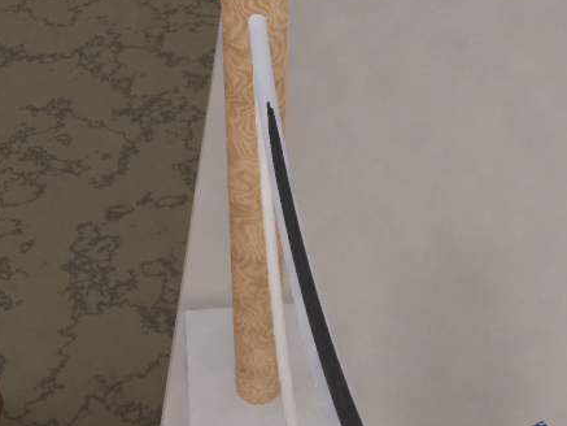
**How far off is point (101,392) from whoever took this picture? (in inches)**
It's roughly 58in from the lens.

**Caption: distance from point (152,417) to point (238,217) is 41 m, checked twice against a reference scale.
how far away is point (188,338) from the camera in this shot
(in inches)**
Somewhere near 23.4in.

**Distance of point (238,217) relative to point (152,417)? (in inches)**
It looks closer to 40.8in, so I'd double-check that 41 m.

